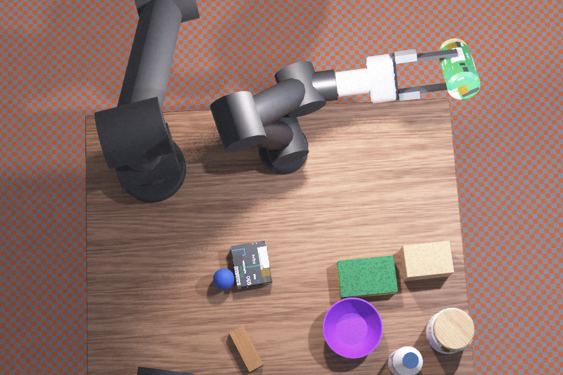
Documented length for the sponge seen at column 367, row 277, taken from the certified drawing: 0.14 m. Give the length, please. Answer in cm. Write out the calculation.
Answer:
Actual size = 14.0 cm, as given
No estimate is needed, so the answer is 14.0 cm.
